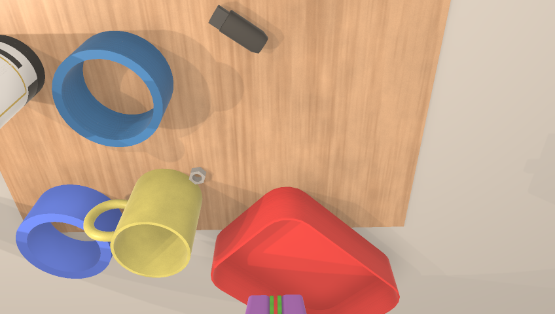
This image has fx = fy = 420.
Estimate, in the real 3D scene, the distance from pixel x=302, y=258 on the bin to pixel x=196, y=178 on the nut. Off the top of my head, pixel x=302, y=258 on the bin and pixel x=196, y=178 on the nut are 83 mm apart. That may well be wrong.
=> 174 mm
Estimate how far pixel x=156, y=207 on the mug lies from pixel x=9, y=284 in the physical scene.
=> 310 mm
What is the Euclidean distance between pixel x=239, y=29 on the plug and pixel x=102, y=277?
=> 386 mm
